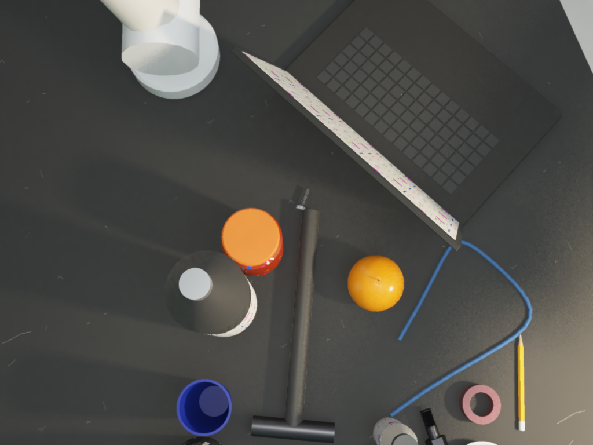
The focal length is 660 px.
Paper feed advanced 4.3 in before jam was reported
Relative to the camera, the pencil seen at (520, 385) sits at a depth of 35.6 in.
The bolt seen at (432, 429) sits 34.6 in from the camera.
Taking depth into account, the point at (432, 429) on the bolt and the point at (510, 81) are 20.4 in apart.
